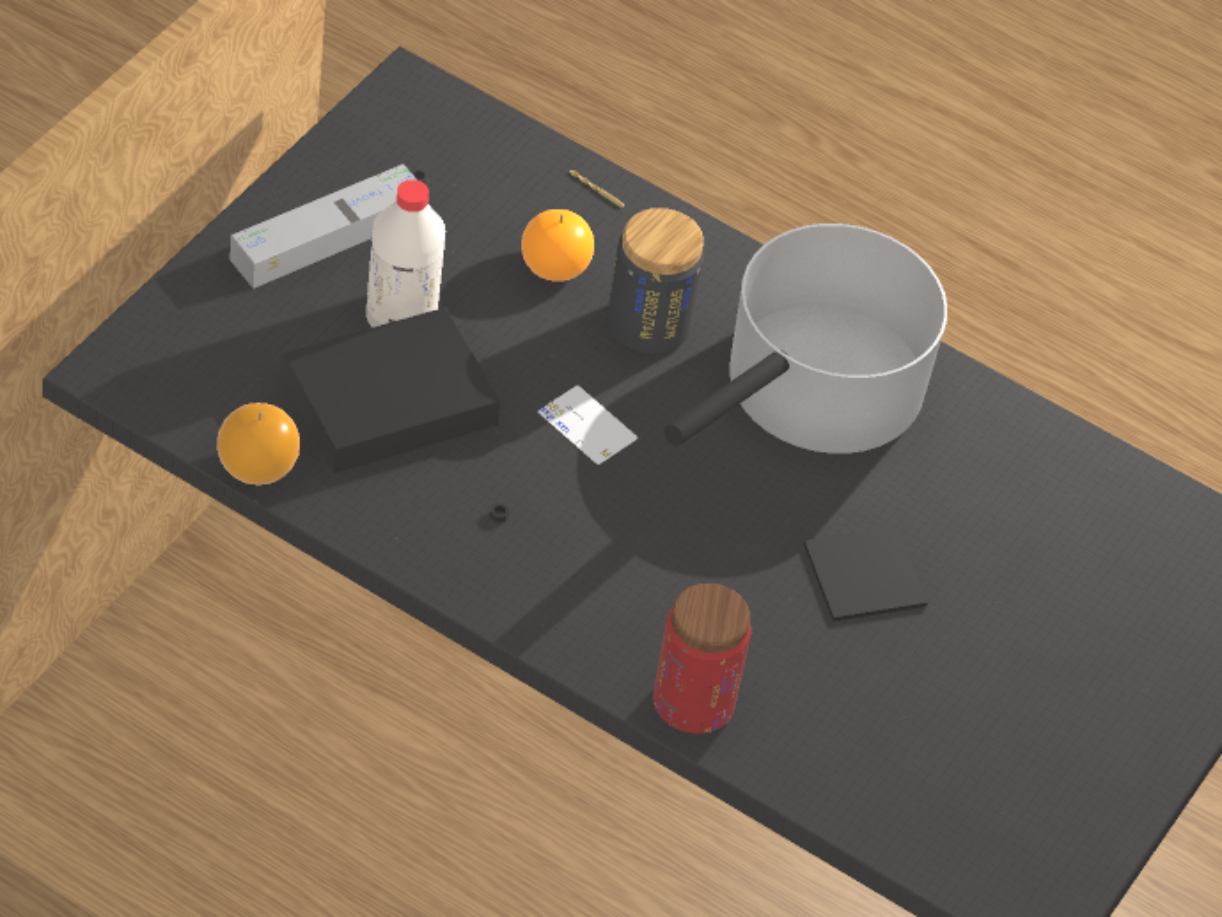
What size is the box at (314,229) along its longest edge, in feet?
0.6
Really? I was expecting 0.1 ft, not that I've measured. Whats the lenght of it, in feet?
0.6
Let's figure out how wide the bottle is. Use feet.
0.2
